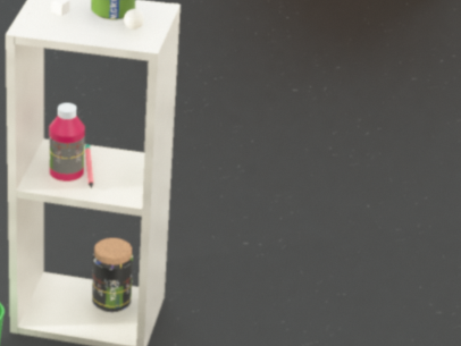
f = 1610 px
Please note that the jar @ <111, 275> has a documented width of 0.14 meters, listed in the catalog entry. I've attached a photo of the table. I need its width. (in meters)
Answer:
0.14
